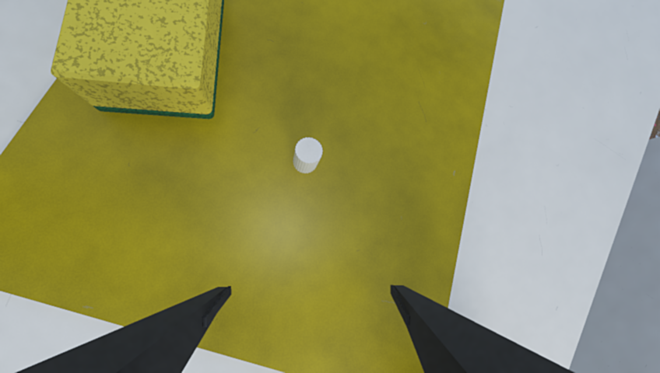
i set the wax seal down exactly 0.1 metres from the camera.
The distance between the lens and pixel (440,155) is 0.207 metres.
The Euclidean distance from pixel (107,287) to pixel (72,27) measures 0.137 metres.
